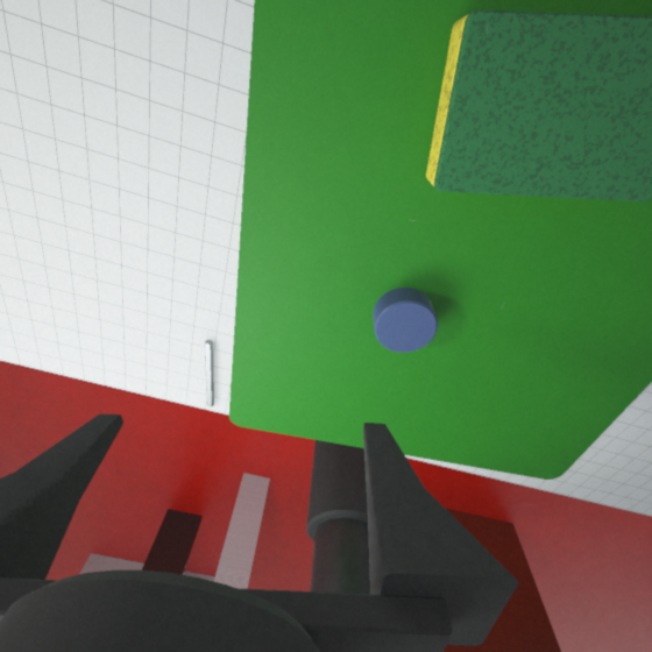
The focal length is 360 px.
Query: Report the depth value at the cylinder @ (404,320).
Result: About 0.241 m from the camera.
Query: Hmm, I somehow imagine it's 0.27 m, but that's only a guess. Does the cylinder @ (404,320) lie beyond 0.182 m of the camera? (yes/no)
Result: yes
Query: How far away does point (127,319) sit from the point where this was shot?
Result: 0.282 m from the camera.
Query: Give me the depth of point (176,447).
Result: Approximately 1.43 m.
